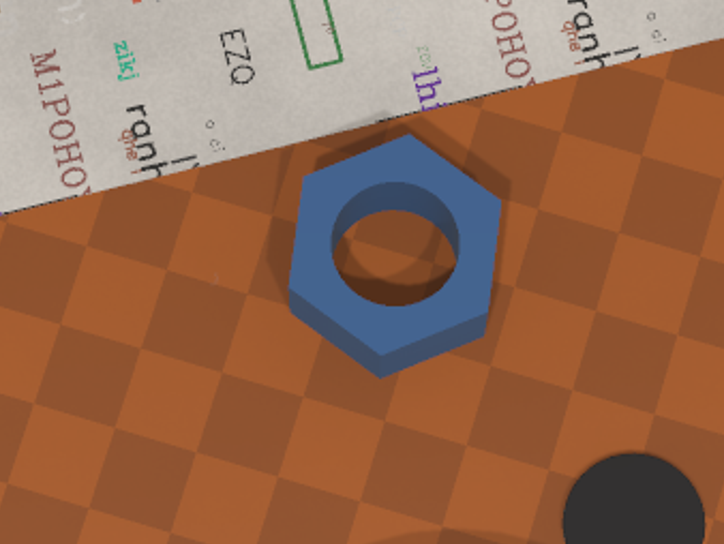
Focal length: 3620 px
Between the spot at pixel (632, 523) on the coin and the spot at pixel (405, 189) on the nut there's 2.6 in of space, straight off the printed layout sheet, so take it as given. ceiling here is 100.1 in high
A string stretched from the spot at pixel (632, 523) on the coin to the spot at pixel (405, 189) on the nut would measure 2.6 in.
